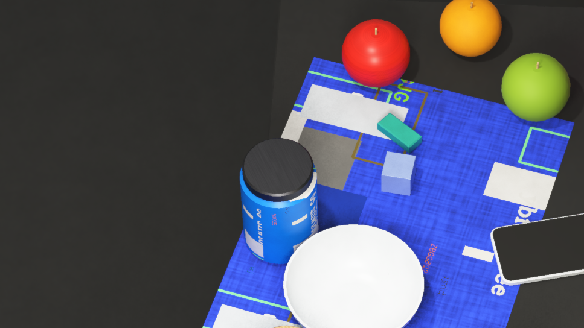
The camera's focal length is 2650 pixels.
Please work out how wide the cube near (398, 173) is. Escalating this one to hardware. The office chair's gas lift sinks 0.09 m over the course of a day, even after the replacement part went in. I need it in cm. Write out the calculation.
Depth ~ 302.2 cm
Opposite edges: (382, 171), (414, 176)
Size in pixels = sqrt((414 - 382)**2 + (176 - 171)**2) = 32 px
Real size = depth * size in pixels / focal length = 302.2 * 32 / 2650 = 3.6 cm
